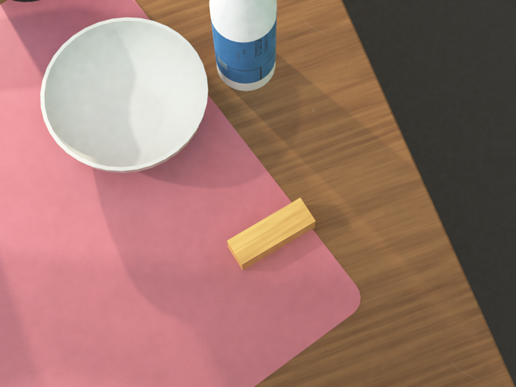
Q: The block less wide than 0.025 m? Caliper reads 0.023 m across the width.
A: yes
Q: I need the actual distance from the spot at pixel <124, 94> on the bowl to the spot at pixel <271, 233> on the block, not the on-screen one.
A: ~0.159 m
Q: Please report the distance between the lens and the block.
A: ~0.621 m
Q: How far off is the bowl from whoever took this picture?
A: ~0.67 m
